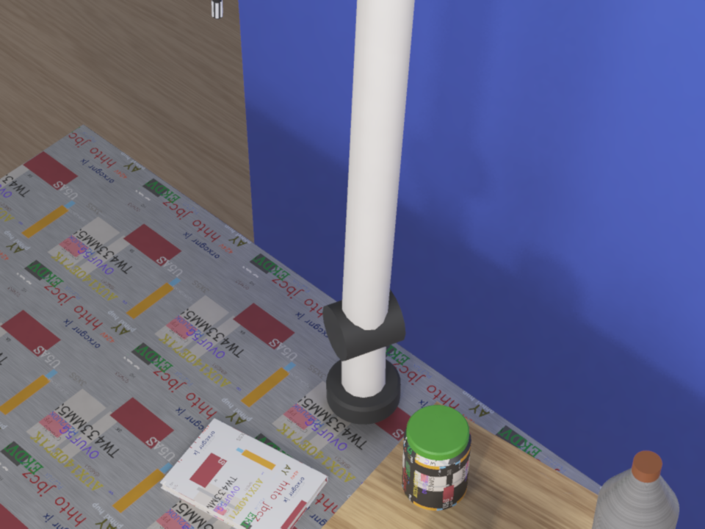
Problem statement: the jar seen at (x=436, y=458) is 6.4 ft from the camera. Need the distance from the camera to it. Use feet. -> 6.4 ft.
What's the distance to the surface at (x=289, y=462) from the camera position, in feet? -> ~6.8 ft.
